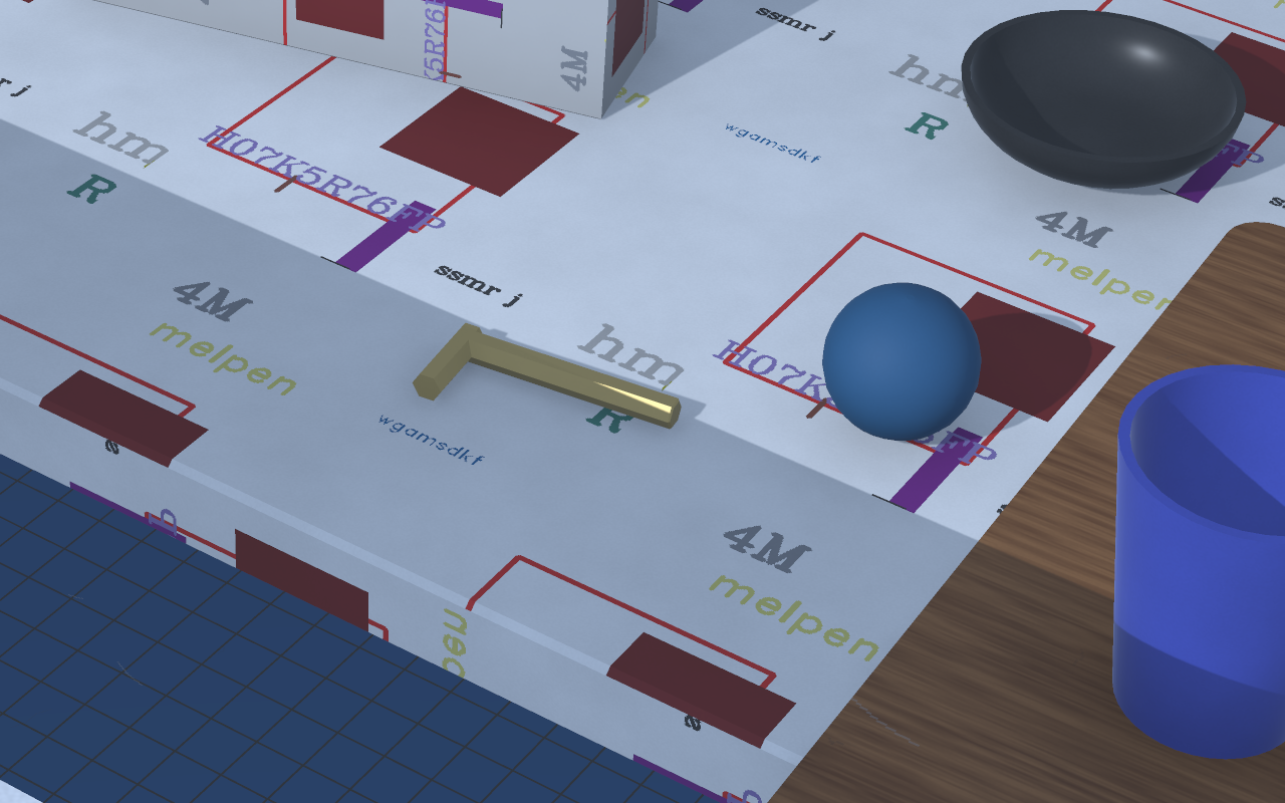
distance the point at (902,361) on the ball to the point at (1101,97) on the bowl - 0.217 meters
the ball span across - 0.045 meters
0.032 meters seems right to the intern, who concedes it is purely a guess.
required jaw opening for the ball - 0.045 meters
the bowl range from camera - 1.083 meters
